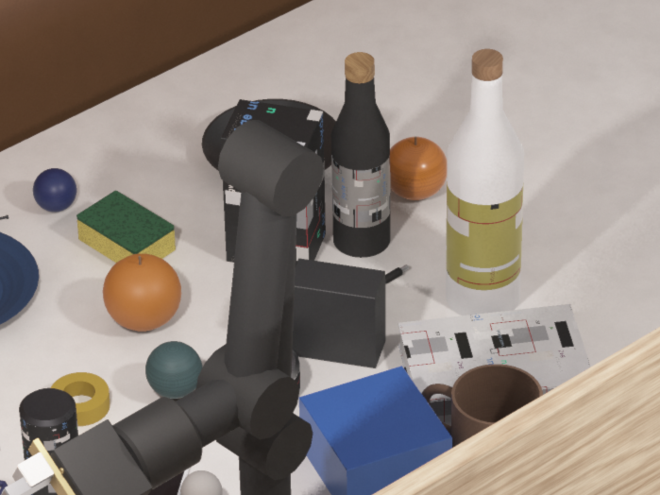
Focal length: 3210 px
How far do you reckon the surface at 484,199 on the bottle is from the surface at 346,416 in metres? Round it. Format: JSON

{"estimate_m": 0.3}

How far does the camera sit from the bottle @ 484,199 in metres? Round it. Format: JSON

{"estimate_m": 3.2}

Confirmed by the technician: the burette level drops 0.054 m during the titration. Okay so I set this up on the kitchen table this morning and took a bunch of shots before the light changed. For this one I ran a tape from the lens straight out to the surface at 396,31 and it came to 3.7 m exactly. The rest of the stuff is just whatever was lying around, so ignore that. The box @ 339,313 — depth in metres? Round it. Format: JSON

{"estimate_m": 3.2}

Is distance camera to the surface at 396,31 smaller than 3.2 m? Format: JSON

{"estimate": false}

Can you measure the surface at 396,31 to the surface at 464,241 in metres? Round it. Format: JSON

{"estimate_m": 0.5}

